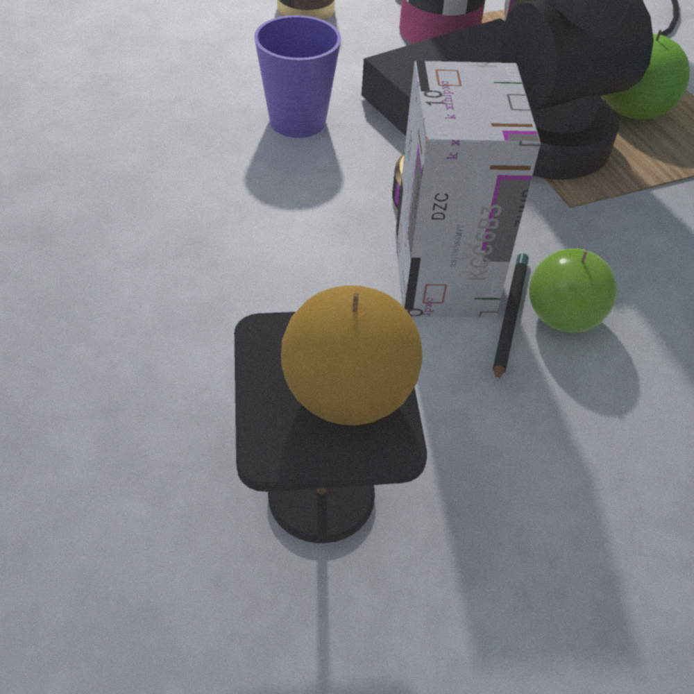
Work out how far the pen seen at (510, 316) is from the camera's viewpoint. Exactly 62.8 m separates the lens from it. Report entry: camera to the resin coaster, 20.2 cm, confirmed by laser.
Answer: 62.8 m can't be right. It looks like about 62.8 cm.
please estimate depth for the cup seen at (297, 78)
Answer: 72.5 cm
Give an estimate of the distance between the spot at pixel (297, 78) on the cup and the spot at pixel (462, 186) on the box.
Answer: 25 cm
